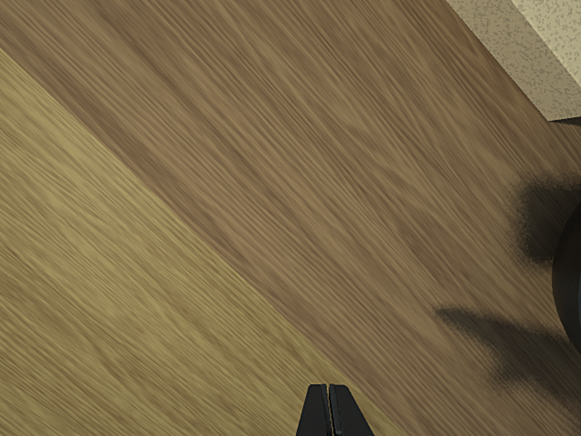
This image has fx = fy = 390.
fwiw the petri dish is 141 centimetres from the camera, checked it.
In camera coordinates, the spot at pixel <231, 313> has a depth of 106 centimetres.
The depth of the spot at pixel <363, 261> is 21 centimetres.
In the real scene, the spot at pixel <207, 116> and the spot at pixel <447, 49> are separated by 13 centimetres, point to point.
